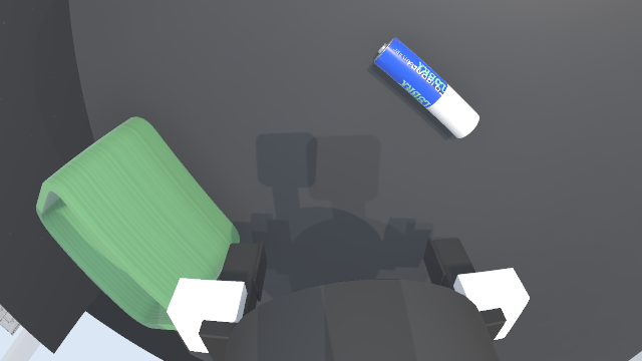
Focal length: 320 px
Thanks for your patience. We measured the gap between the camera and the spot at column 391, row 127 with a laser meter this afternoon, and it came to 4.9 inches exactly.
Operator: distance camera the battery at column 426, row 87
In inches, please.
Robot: 3.9 inches
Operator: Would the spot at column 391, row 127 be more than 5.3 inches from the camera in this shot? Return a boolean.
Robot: false
